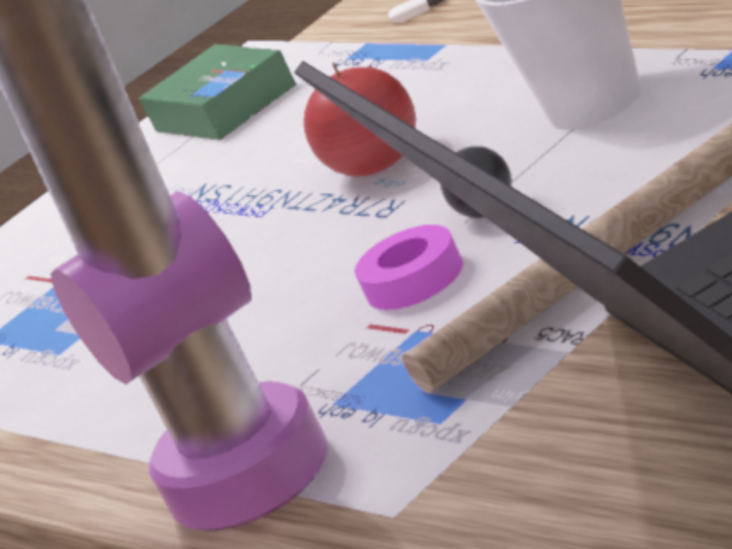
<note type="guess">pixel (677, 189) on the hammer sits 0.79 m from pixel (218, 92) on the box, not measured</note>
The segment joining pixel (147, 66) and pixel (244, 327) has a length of 3.21 m.
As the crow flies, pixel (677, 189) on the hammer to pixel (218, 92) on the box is 0.48 m.
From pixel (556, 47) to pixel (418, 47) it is 0.27 m.
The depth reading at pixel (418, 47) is 1.78 m.
